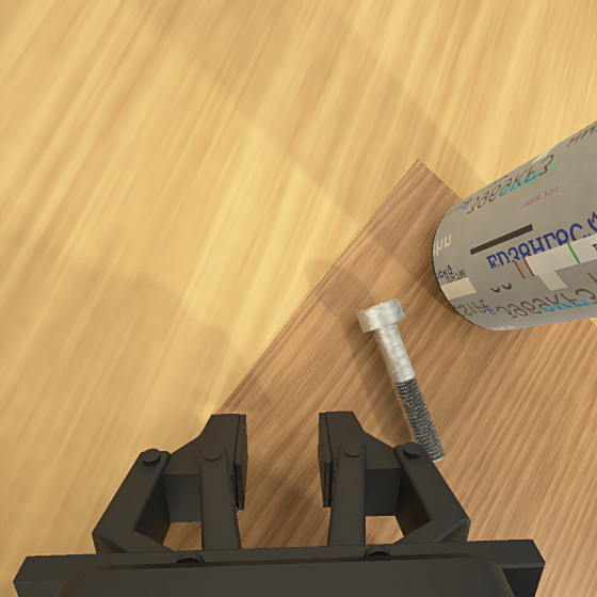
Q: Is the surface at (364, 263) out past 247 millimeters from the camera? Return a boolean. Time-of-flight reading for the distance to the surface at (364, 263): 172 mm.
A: False.
